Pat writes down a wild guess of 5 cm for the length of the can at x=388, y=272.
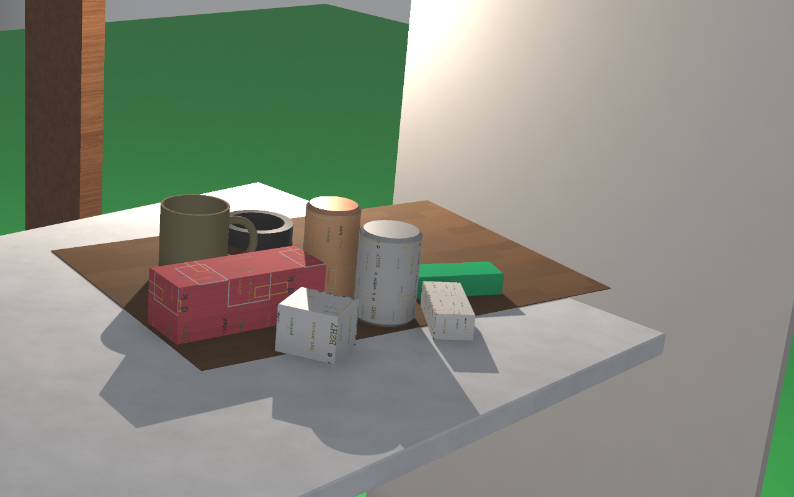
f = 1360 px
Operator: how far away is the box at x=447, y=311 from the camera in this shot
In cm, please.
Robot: 157
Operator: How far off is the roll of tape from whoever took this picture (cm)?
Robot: 188
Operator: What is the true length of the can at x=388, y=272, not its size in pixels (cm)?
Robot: 12
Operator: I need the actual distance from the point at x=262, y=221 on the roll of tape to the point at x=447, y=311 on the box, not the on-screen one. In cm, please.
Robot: 41
